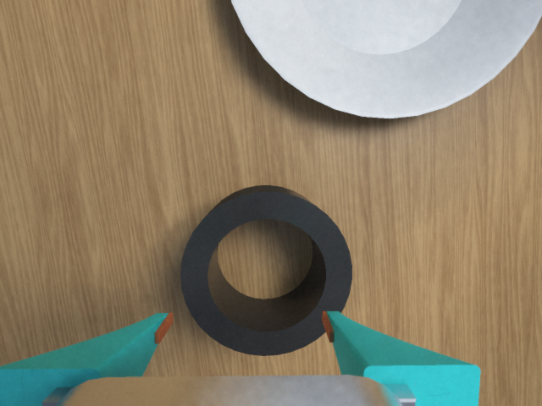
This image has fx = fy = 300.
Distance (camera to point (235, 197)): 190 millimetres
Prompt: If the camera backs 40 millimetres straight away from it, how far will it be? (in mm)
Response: 230

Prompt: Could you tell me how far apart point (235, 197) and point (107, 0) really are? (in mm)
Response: 171

